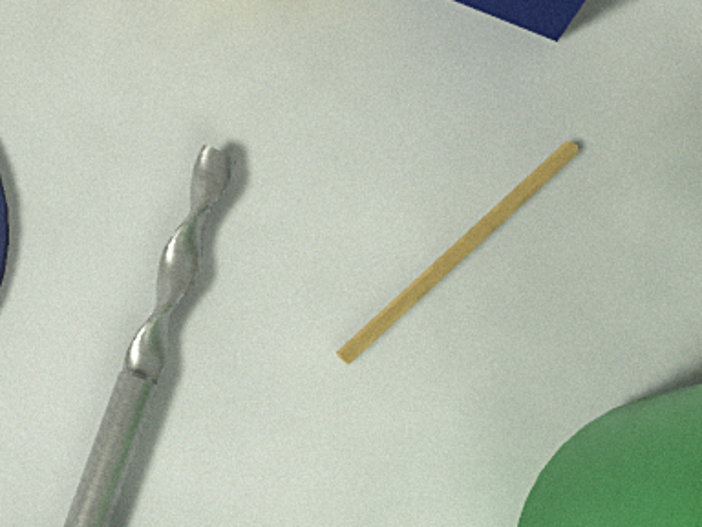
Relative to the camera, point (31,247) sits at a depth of 254 mm.
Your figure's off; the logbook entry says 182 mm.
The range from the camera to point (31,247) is 182 mm.
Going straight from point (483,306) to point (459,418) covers 20 mm.
